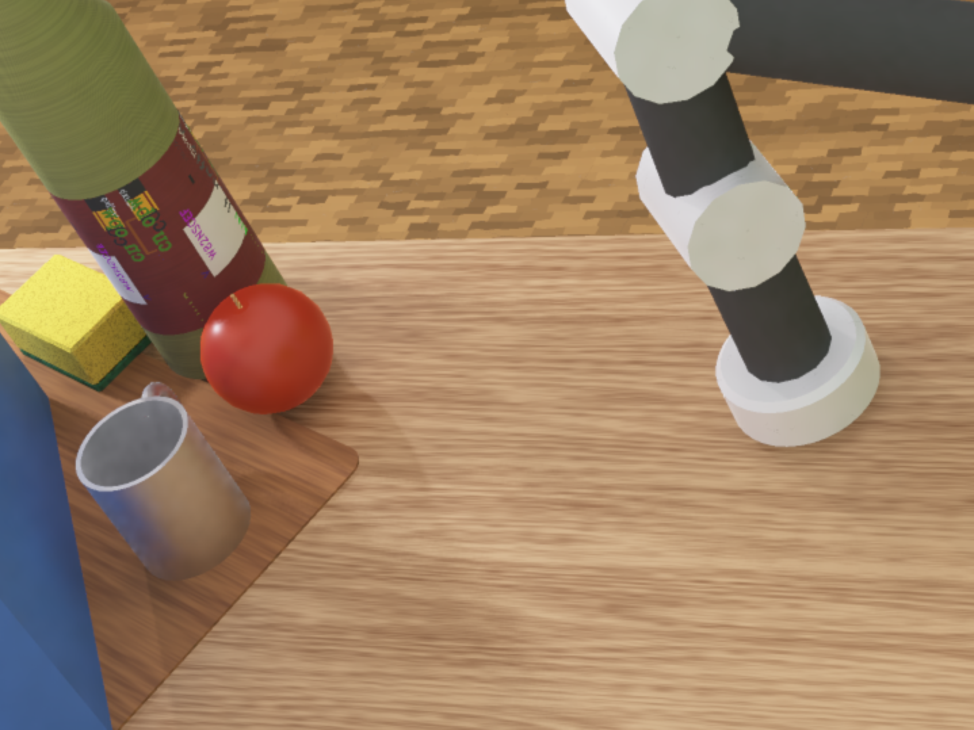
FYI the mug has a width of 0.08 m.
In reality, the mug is 0.08 m wide.
